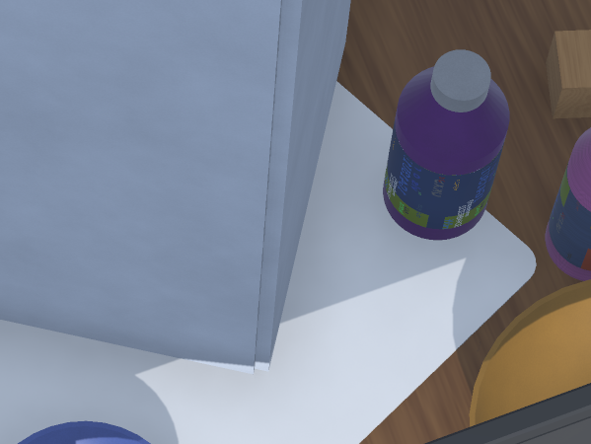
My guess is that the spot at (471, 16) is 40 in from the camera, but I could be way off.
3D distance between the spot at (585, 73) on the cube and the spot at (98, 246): 12.8 in
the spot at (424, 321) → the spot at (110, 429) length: 7.5 in
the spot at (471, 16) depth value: 54 in
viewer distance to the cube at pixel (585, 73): 51.8 in
